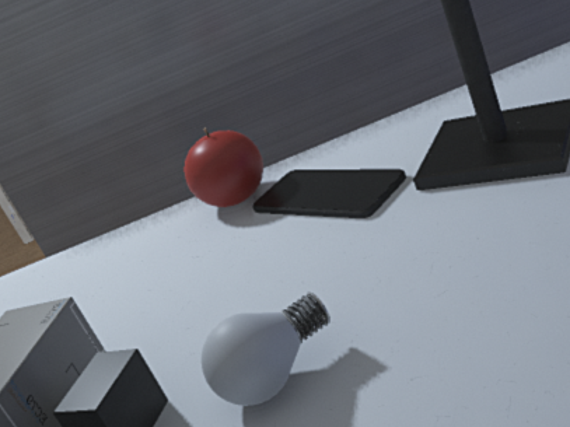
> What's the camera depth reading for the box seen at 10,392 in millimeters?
roughly 490 mm
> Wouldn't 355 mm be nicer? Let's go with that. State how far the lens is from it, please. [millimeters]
roughly 490 mm
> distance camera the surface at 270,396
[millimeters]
roughly 476 mm
